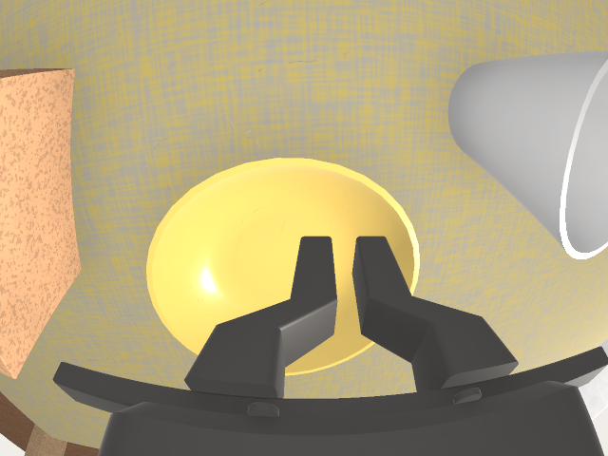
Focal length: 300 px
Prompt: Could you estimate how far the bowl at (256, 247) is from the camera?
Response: 6.4 inches

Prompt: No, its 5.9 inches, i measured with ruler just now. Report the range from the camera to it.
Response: 5.9 inches

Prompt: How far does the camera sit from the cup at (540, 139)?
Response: 2.7 inches

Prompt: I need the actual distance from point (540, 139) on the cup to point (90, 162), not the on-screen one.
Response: 7.1 inches

